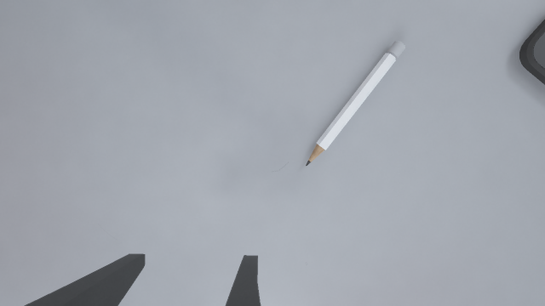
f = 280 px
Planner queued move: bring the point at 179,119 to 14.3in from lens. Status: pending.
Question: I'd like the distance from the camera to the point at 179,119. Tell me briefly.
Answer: 6.9in.

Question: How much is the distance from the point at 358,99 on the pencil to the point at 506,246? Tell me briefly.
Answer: My estimate is 4.9in.

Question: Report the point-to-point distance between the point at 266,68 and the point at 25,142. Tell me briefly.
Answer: That's roughly 6.4in.

